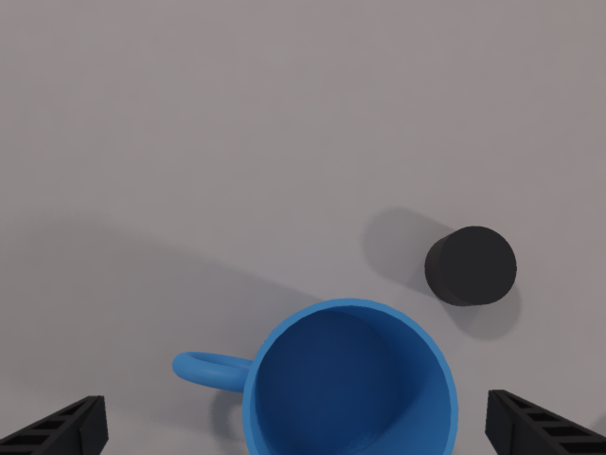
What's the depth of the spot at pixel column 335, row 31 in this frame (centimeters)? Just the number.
32.9
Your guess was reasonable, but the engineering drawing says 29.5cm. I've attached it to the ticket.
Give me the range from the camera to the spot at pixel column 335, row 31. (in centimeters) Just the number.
29.5
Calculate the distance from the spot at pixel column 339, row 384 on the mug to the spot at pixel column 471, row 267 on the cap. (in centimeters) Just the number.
8.8
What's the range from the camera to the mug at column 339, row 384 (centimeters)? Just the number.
25.4
